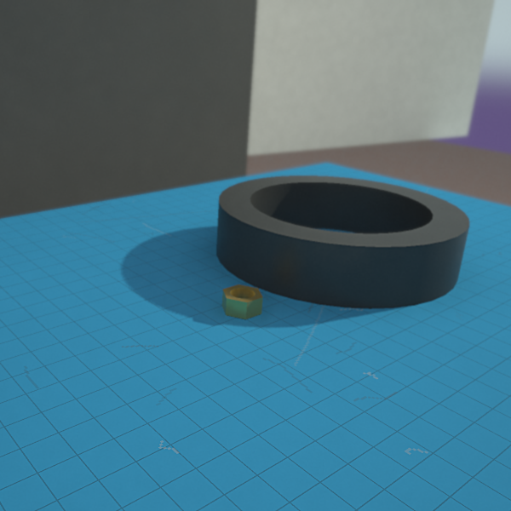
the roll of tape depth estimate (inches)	7.9
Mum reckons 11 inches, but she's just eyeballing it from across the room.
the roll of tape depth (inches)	7.9
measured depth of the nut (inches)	7.7
